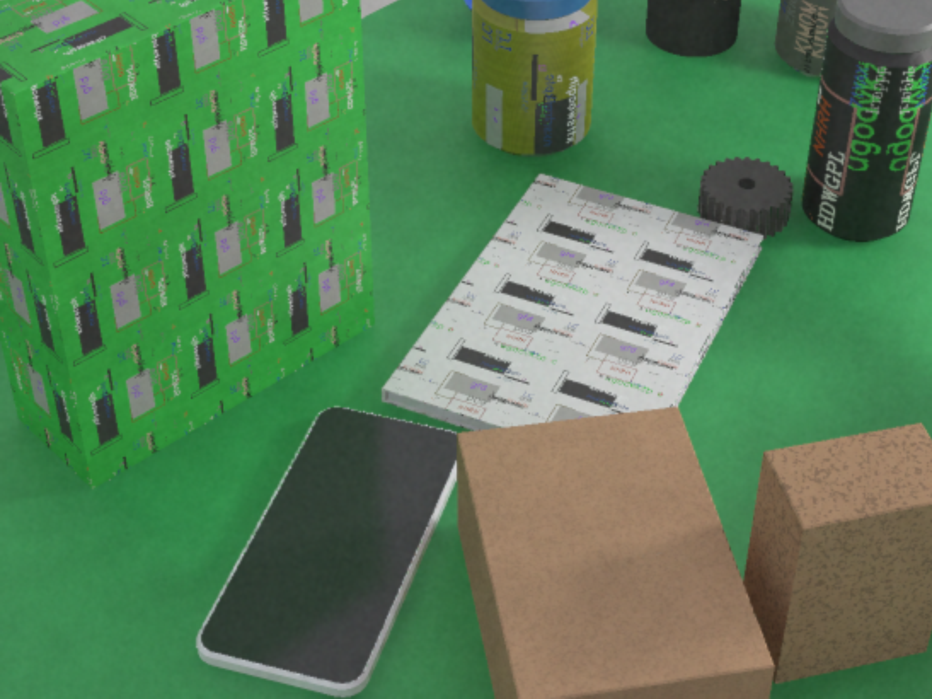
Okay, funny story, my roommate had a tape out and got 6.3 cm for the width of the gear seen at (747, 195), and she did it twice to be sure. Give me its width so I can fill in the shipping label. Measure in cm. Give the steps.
Actual size ≈ 6.3 cm, as given
There's nothing to calculate: the width is 6.3 cm.
